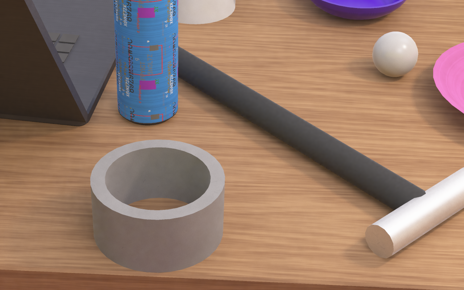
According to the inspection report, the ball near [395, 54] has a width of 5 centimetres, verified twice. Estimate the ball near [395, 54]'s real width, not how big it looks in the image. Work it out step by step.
True size = 5.0 cm (given)
There's nothing to calculate: the width is 5.0 cm.
